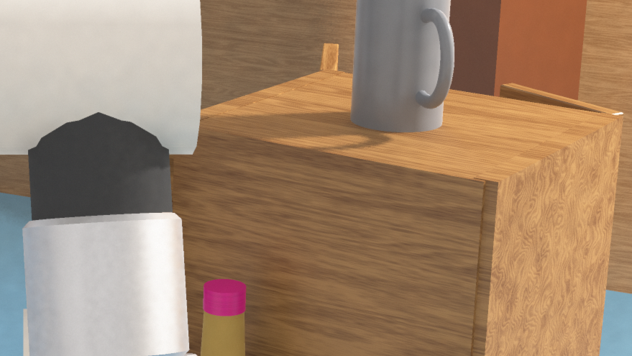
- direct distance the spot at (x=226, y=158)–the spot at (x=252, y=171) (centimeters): 2.3
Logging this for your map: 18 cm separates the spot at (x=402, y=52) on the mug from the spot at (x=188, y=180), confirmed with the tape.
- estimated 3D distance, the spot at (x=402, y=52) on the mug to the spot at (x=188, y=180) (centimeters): 18
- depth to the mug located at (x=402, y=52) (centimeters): 118.2
